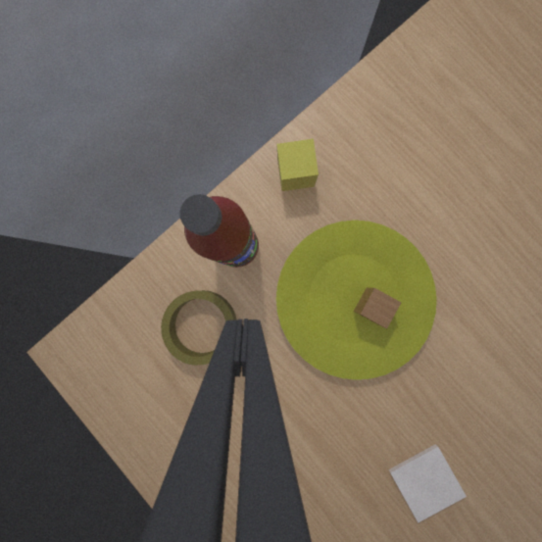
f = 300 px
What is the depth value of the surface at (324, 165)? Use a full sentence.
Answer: The scene depth at the surface at (324, 165) is 41.6 cm.
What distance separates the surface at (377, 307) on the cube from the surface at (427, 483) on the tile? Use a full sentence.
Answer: The Euclidean distance from the surface at (377, 307) on the cube to the surface at (427, 483) on the tile measures 24.6 cm.
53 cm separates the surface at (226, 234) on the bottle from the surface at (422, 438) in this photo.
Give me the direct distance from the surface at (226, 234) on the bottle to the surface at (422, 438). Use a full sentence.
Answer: Measured in 3D, the distance from the surface at (226, 234) on the bottle to the surface at (422, 438) is 53 cm.
